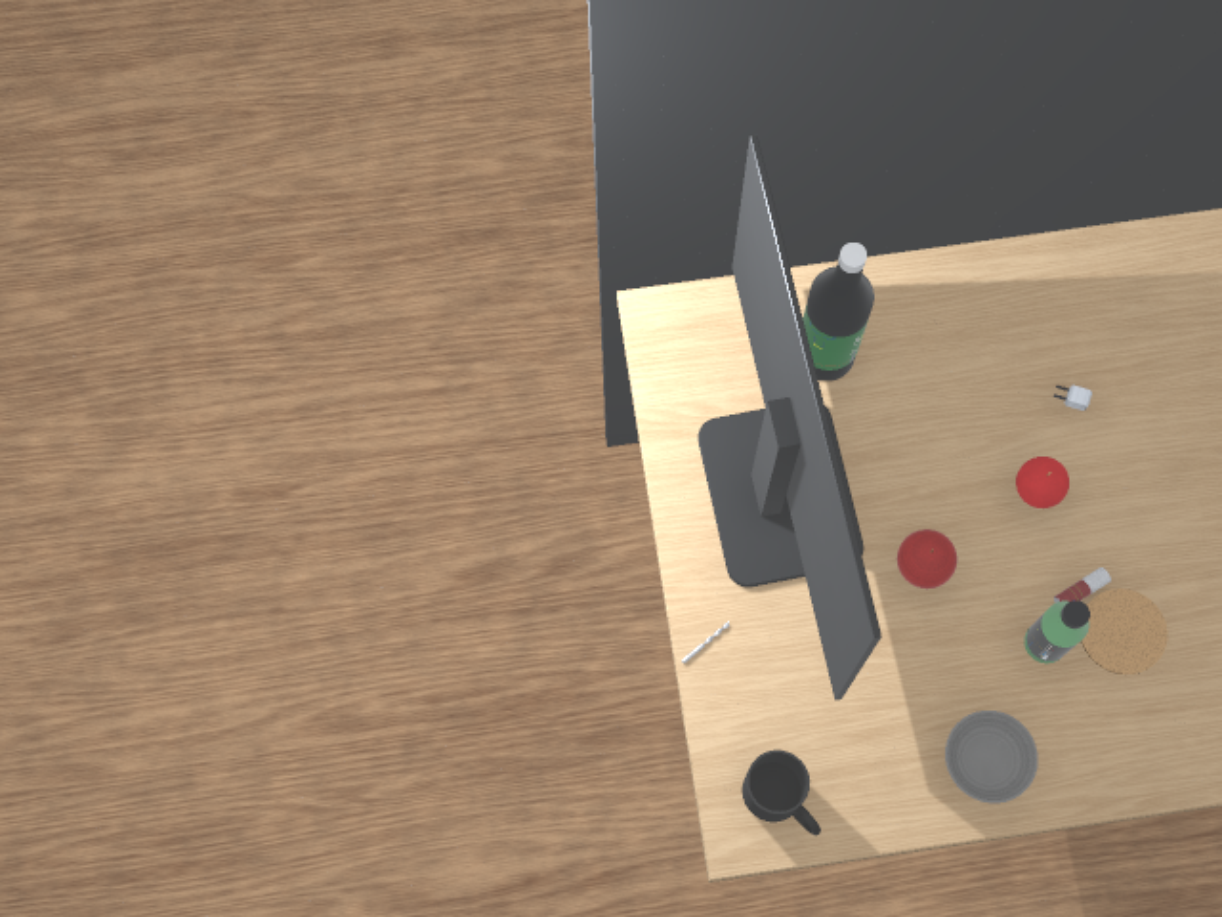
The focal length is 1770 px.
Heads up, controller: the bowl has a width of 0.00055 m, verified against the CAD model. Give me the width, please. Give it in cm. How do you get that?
0.00055 m can't be right, so I'll go by the picture.
Distance from the camera ≈ 207.4 cm
Endpoints: (946, 756), (1037, 756)
Apparent span = 1037 - 946 = 91 px
Physical span = distance from the camera · apparent span / focal length = 207.4 · 91 / 1770 = 10.7 cm
